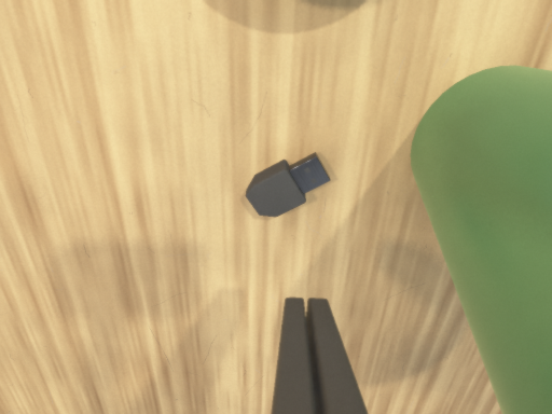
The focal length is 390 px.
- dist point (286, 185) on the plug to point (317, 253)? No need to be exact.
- About 4 centimetres.
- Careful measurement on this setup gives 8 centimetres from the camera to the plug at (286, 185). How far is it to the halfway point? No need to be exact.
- That comes to 4 centimetres.
